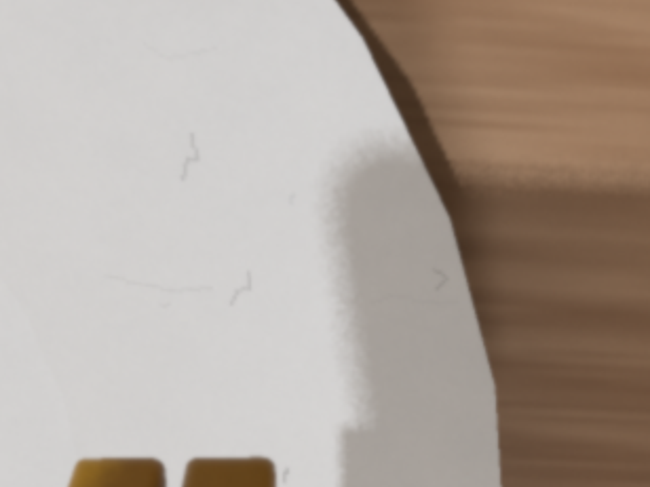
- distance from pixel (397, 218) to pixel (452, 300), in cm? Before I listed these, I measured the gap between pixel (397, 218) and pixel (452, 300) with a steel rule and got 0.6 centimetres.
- 0.6 centimetres
